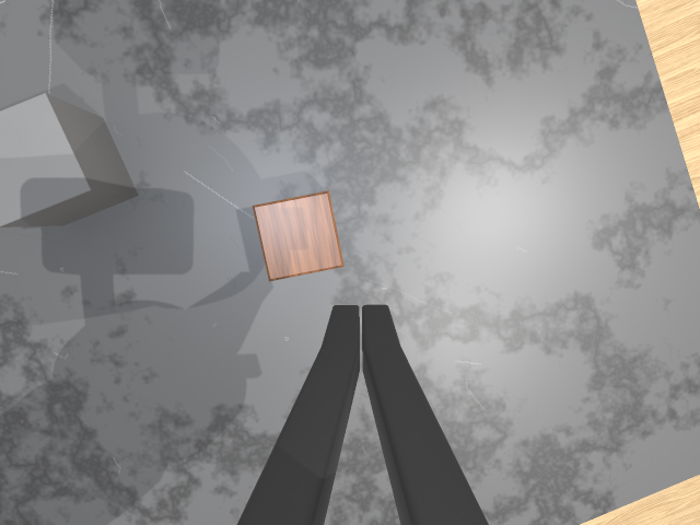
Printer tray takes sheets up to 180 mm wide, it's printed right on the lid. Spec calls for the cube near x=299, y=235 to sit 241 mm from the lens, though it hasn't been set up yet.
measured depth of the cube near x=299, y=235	188 mm
